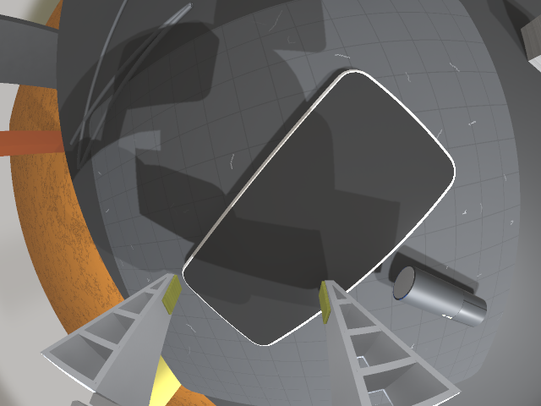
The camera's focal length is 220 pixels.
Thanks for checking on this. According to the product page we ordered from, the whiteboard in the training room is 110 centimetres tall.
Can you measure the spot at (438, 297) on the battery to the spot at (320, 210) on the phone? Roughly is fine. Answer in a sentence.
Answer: The distance is about 7 centimetres.
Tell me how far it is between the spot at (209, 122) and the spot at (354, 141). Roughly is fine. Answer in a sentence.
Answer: I'd say 7 centimetres.
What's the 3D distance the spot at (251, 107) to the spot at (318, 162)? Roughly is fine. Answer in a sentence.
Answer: The distance is about 4 centimetres.
